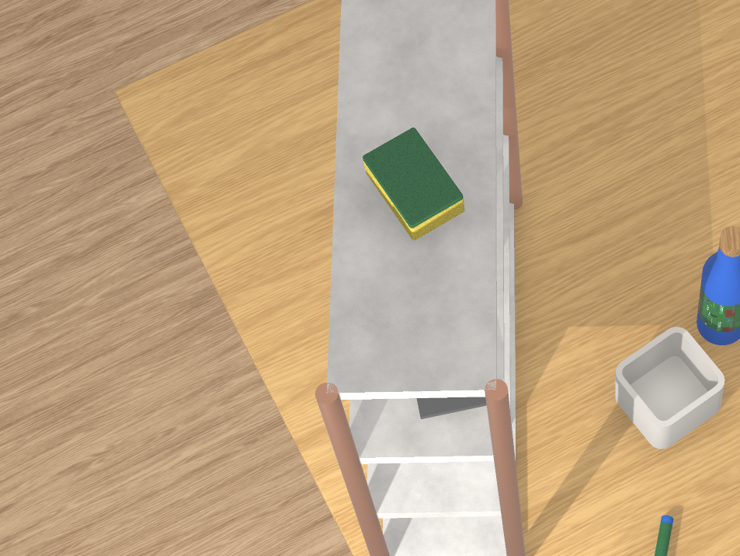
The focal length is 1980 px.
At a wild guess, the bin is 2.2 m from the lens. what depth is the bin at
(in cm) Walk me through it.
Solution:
Actual size ≈ 11.6 cm
Edge pixels: (628, 416), (709, 358)
Size in pixels = sqrt((709 - 628)^2 + (416 - 358)^2) = 100 px
Distance from the camera = focal length * actual size / size in pixels = 1980 * 11.6 / 100 = 229.7 cm
